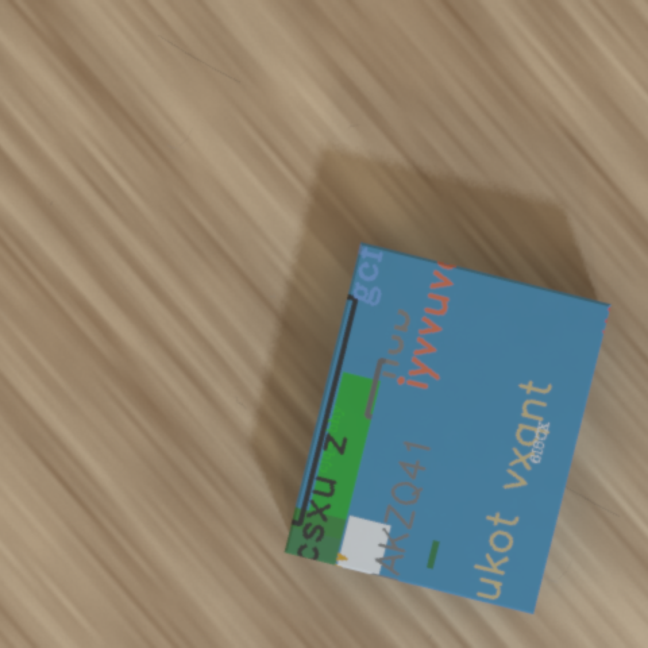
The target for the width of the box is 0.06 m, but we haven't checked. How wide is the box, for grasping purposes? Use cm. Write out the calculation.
Distance from the camera ≈ 41.0 cm
Edges: (323, 397), (571, 459)
Size in the image = √((571 - 323)² + (459 - 397)²) = 256 px
Focal length ≈ 1520 px
True size = distance from the camera × size in the image / focal length = 41.0 × 256 / 1520 = 6.9 cm
